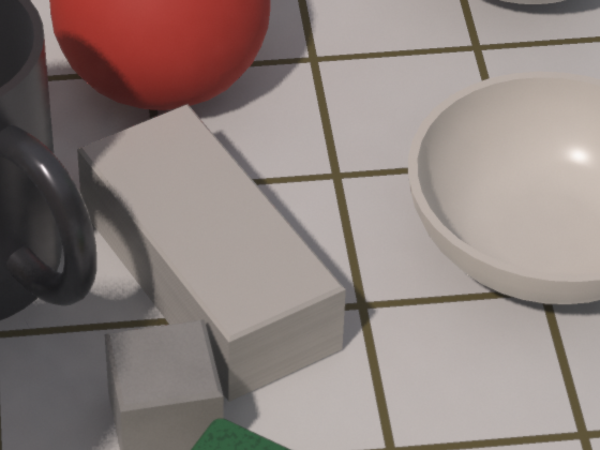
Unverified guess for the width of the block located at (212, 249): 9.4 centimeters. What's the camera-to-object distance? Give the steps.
Real size ≈ 5.0 cm
Endpoints: (148, 296), (270, 202)
Size in the image = √((270 − 148)² + (296 − 202)²) = 154 px
Focal length ≈ 2170 px
Distance from the camera = focal length × real size / size in the image = 2170 × 5.0 / 154 = 70.5 cm
